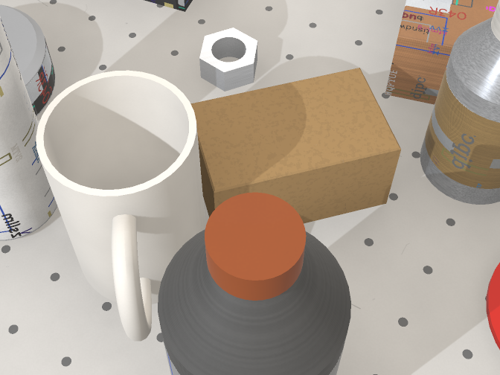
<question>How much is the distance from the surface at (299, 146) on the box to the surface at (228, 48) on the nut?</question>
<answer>0.12 m</answer>
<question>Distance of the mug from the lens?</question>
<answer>0.366 m</answer>
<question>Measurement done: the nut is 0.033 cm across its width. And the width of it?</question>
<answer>That 0.033 cm doesn't fit this picture. I'd estimate 0.033 m.</answer>
